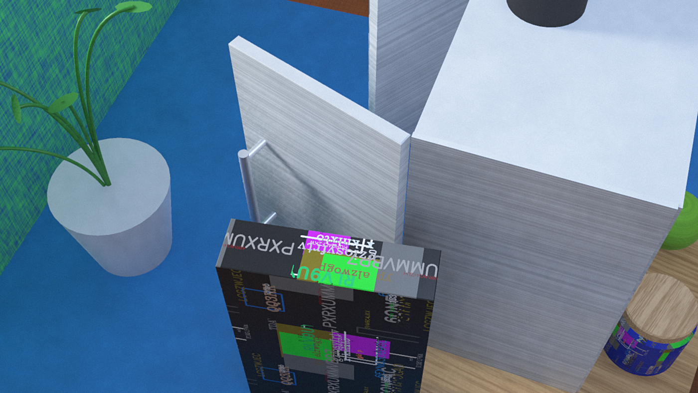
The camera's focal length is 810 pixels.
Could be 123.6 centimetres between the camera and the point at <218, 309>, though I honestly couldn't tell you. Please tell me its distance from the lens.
100.3 centimetres
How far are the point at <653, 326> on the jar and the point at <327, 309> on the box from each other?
37.9 centimetres
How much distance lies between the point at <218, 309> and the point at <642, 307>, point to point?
49.7 centimetres
